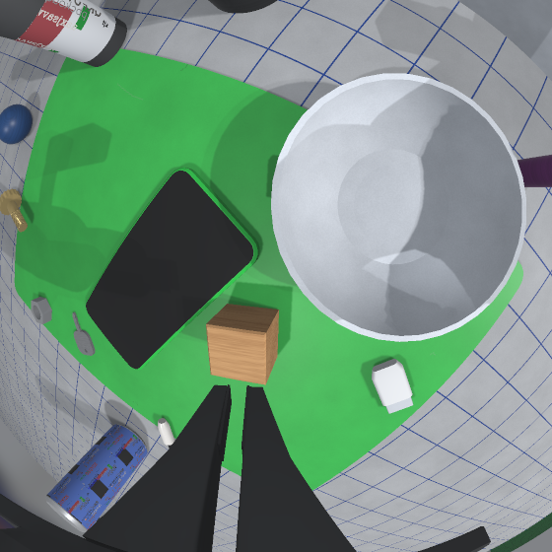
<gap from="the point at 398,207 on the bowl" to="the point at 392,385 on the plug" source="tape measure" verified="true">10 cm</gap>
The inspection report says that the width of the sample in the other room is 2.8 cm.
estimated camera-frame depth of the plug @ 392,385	14.5 cm
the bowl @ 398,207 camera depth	12.4 cm
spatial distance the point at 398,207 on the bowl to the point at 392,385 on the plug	10 cm
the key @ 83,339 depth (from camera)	20.2 cm
